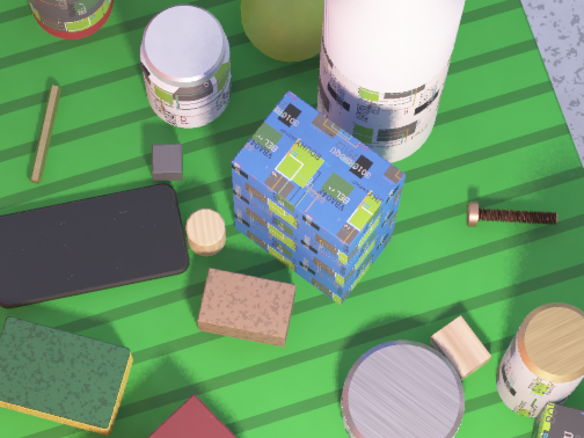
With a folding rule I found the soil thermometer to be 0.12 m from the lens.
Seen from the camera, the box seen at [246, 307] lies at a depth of 1.4 m.
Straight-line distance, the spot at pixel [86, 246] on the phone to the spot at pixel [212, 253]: 0.1 m.
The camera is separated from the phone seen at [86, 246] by 1.4 m.
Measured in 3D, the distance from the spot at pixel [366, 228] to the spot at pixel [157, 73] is 0.2 m.
